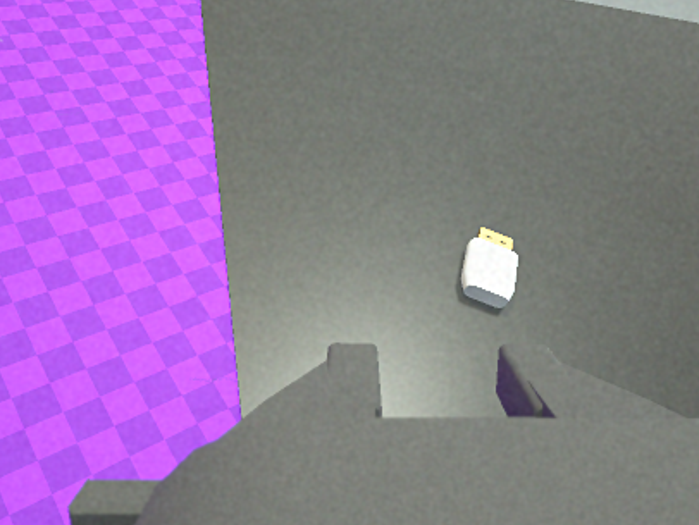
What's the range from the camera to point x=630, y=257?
~275 millimetres
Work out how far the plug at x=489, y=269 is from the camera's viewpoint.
~234 millimetres
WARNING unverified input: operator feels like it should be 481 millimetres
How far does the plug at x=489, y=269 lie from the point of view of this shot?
~234 millimetres
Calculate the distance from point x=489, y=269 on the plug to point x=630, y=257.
~84 millimetres
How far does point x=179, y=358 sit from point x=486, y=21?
~295 millimetres
